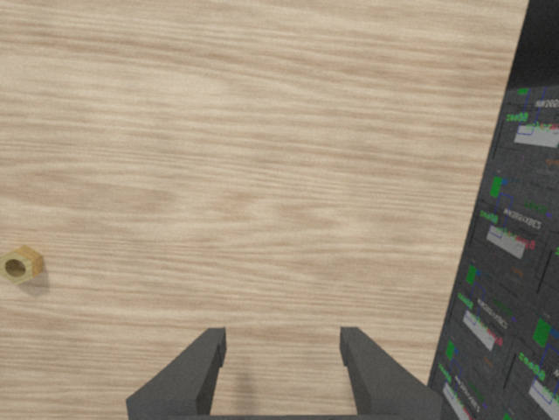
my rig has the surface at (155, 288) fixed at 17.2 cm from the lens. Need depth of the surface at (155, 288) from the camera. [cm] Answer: 17.2 cm
